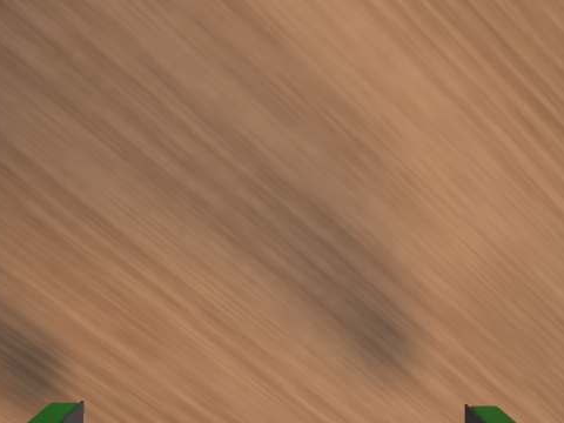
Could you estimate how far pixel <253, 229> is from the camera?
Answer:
roughly 140 mm
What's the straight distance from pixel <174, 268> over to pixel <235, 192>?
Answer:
roughly 27 mm
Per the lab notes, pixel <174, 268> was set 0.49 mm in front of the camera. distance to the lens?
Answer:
That 0.49 mm doesn't fit this picture. I'd estimate 140 mm.
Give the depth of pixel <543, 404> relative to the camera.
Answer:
roughly 164 mm
